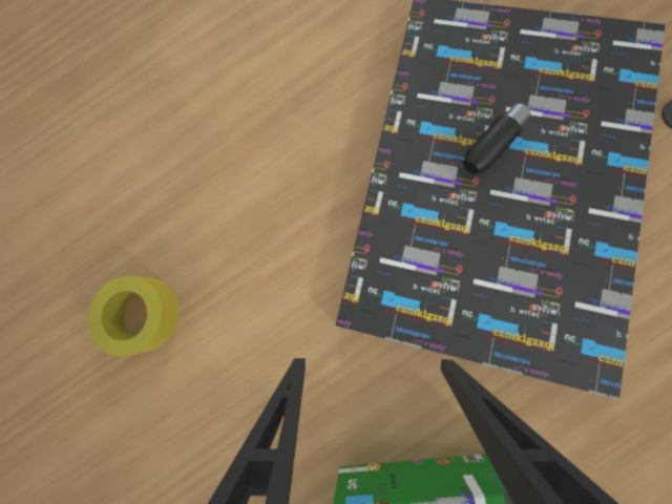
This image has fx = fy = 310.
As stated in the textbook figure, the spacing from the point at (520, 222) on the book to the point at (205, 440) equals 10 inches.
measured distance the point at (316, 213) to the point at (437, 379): 6 inches
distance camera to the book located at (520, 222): 8 inches
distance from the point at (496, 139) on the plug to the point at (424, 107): 2 inches
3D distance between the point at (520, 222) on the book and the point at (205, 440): 10 inches
